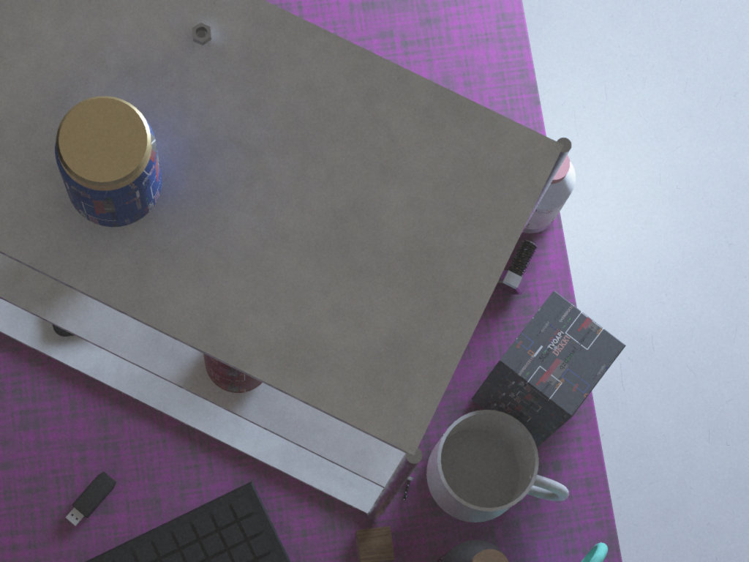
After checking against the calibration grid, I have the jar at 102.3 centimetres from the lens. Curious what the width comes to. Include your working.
Depth = 102.3 cm (given)
Endpoints: (60, 172), (156, 150)
Apparent span = √((156 − 60)² + (172 − 150)²) = 98 px
Focal length ≈ 1800 px
Physical span = depth × apparent span ÷ focal length = 102.3 × 98 ÷ 1800 = 5.6 cm
